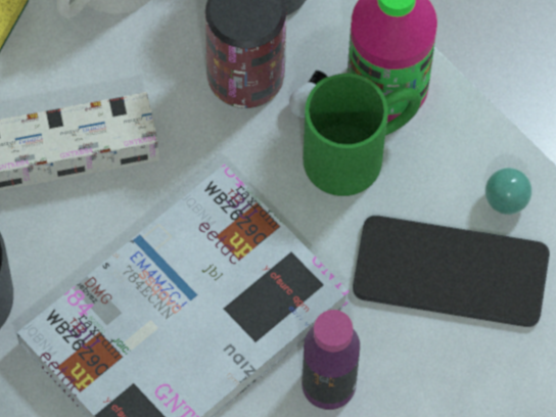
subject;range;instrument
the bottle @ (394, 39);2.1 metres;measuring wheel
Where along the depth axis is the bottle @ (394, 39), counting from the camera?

2.1 metres.

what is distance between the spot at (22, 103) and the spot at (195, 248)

0.18 metres.

